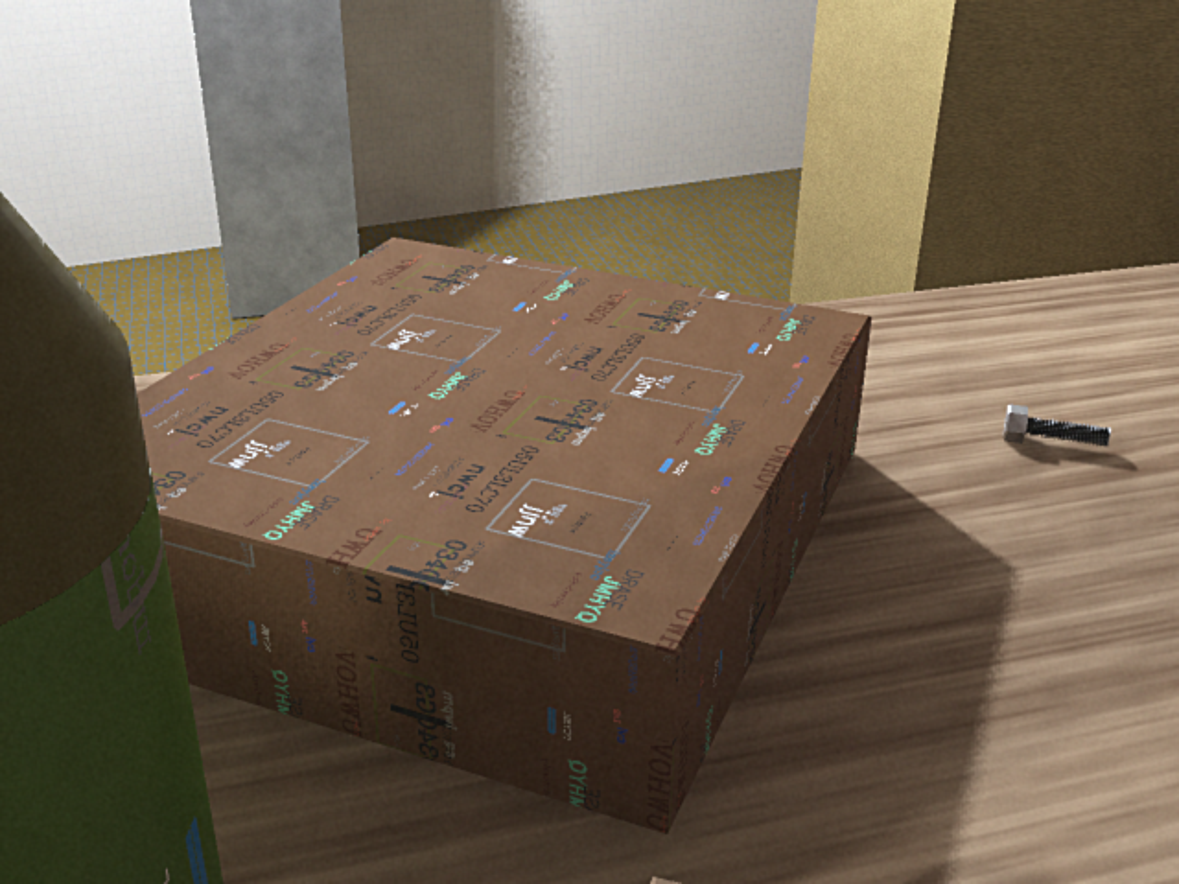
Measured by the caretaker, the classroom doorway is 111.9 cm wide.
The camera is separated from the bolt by 36.8 cm.
